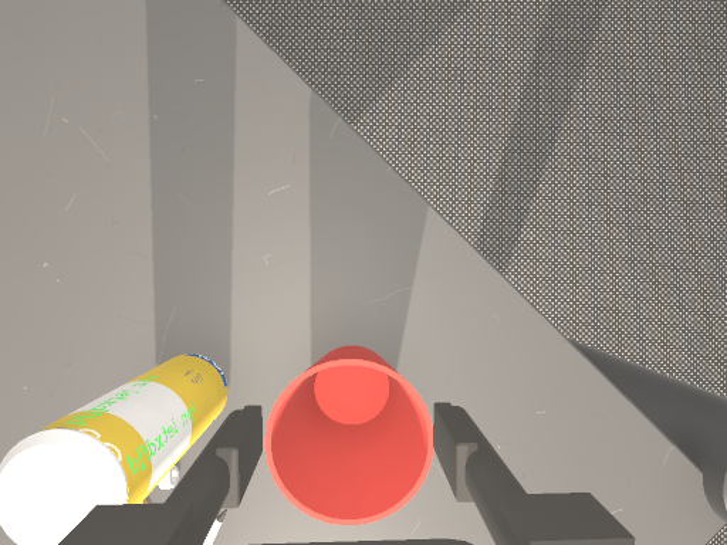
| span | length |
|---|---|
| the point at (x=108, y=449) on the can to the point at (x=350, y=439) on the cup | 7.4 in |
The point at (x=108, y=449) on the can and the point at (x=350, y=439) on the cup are 7.4 in apart.
